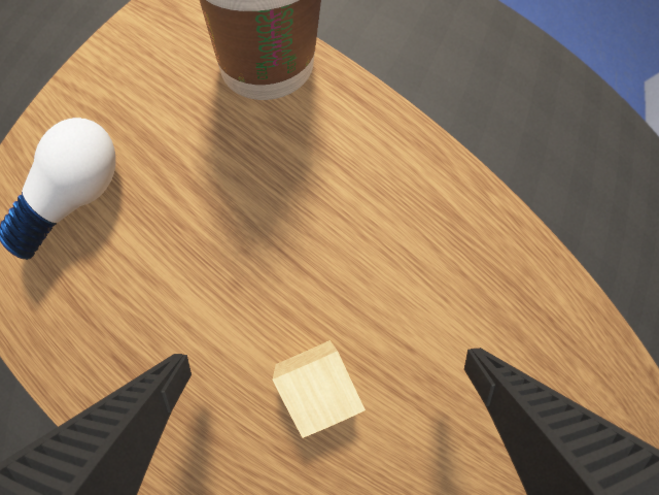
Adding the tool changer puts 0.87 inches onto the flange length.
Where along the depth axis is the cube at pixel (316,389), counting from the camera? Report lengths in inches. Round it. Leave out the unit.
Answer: 5
